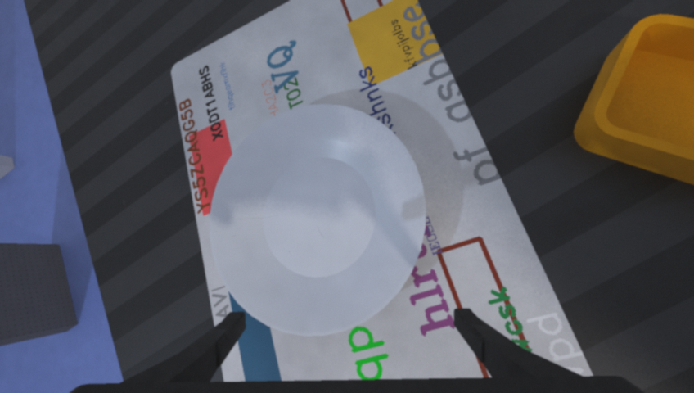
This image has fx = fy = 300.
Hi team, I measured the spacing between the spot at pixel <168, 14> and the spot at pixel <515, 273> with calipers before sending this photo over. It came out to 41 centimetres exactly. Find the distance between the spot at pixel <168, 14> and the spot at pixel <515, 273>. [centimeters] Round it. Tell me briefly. The distance from the spot at pixel <168, 14> to the spot at pixel <515, 273> is 41 centimetres.
